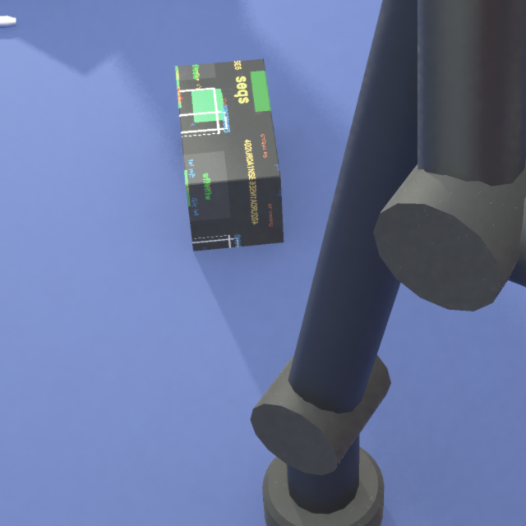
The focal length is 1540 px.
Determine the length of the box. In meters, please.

0.15m

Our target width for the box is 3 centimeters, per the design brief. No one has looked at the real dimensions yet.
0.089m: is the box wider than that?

no

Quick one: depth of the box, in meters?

1.156m

